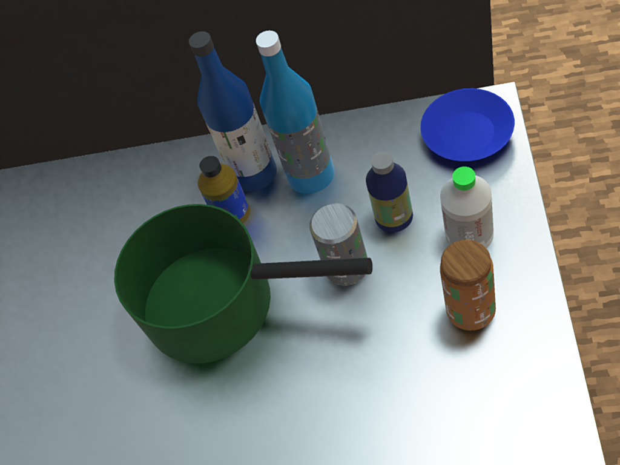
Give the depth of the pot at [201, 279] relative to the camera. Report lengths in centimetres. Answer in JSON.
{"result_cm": 141}

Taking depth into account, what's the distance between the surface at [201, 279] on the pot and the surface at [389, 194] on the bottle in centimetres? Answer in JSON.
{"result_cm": 31}

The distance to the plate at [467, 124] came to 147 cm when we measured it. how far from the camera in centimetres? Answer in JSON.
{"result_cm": 147}

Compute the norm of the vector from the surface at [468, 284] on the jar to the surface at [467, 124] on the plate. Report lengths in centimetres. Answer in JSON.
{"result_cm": 38}

